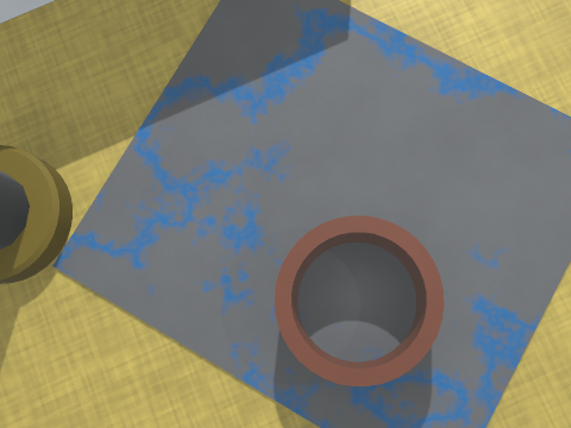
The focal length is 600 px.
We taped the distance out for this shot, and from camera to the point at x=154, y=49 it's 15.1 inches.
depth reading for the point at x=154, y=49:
15.1 inches
